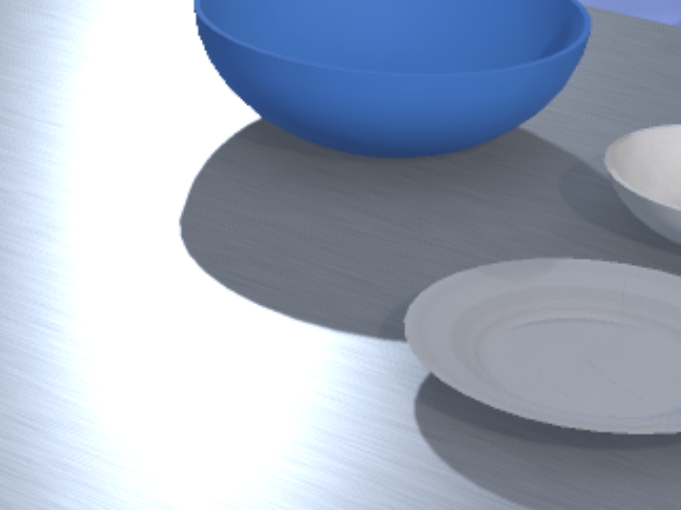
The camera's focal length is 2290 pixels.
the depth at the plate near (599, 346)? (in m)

0.872

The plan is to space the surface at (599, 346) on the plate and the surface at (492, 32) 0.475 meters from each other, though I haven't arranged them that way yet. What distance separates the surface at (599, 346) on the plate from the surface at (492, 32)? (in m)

0.287

